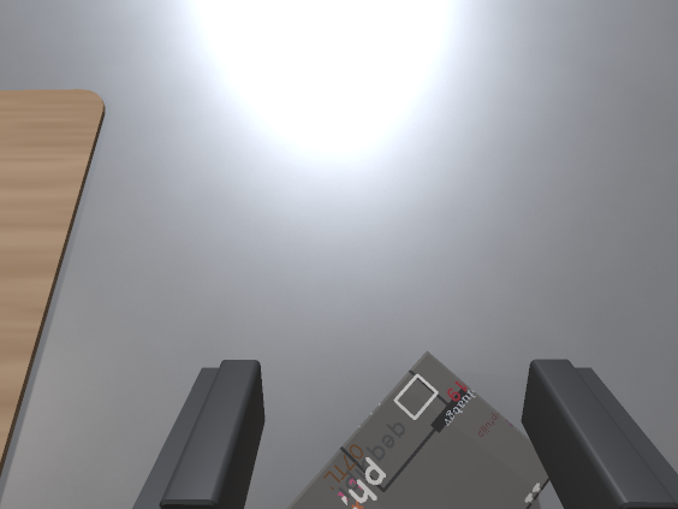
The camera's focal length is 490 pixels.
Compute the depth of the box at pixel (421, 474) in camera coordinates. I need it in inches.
4.9 inches

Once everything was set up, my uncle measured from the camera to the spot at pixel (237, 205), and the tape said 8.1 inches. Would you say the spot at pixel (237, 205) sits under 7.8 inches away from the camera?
no

